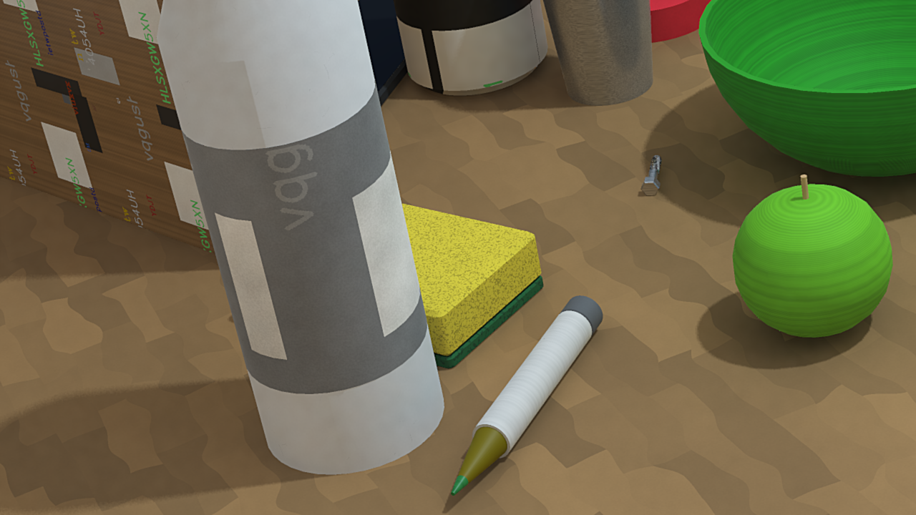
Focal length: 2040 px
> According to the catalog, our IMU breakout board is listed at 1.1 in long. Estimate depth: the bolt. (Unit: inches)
38.1 in
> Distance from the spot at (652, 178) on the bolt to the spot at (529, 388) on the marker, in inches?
7.2 in
